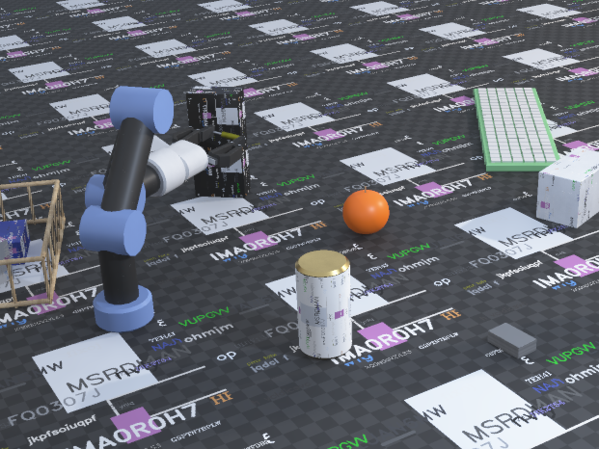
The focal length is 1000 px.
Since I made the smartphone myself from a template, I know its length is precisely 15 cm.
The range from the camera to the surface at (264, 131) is 198 cm.
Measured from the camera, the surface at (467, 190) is 168 cm away.
